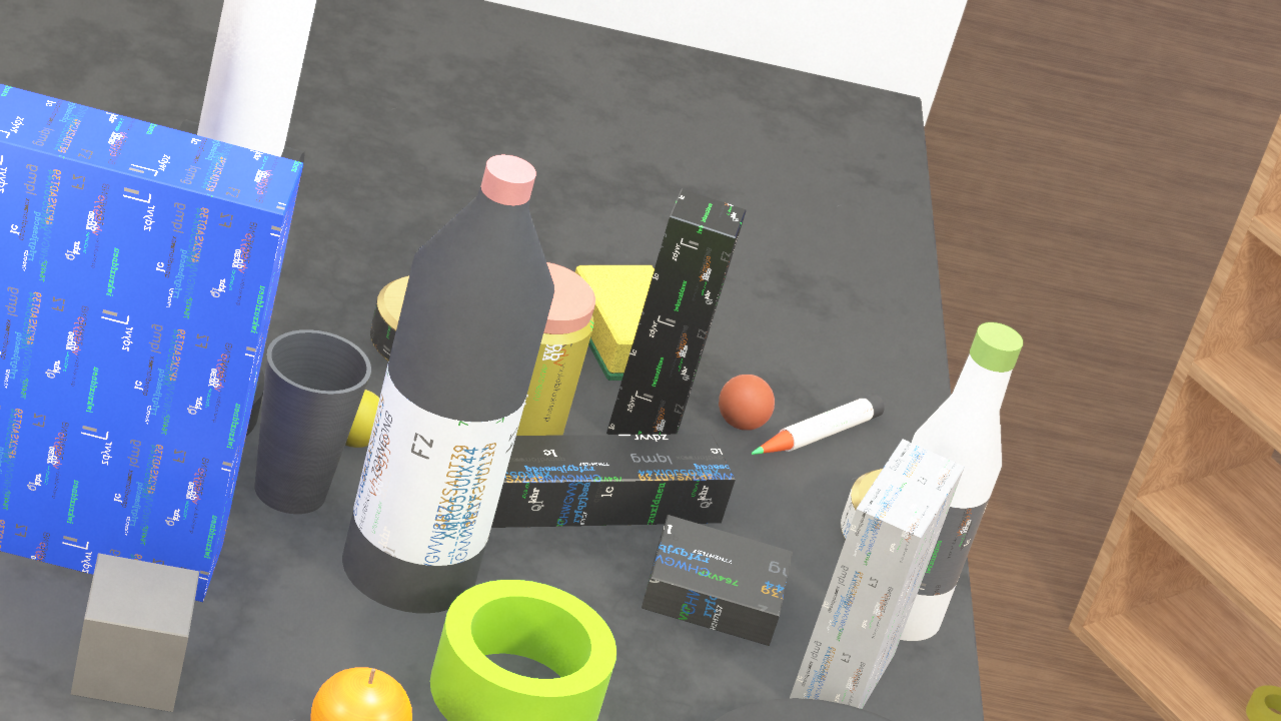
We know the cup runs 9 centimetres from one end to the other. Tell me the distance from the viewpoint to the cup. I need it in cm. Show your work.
Actual size ≈ 9.0 cm, as given
Opposite edges: (304, 512), (321, 332)
Apparent size = √((321 - 304)² + (512 - 332)²) = 181 px
Focal length ≈ 3180 px
Depth = focal length · actual size / apparent size = 3180 · 9.0 / 181 = 158.1 cm
